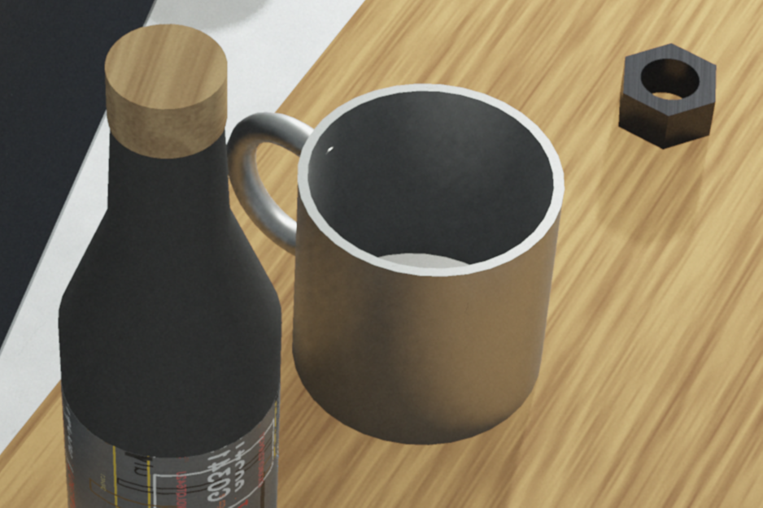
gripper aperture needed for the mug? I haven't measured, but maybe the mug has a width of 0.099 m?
0.086 m, roughly.
